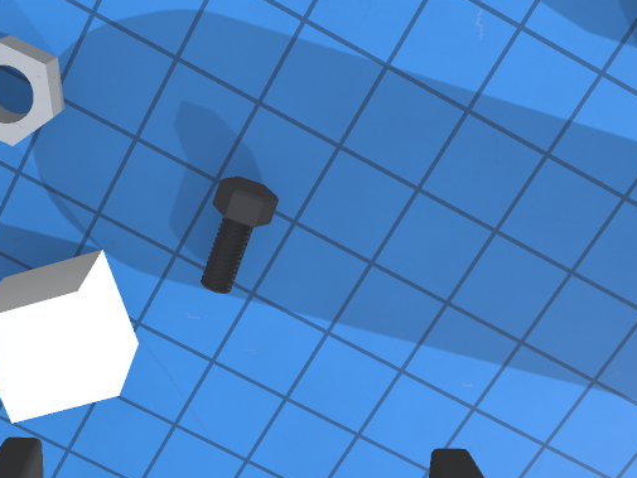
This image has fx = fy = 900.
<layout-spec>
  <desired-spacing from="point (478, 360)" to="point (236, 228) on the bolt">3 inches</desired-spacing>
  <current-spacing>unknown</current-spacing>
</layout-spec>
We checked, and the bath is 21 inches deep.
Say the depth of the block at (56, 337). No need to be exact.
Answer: Around 10 inches.
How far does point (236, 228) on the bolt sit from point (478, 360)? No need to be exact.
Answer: Around 4 inches.
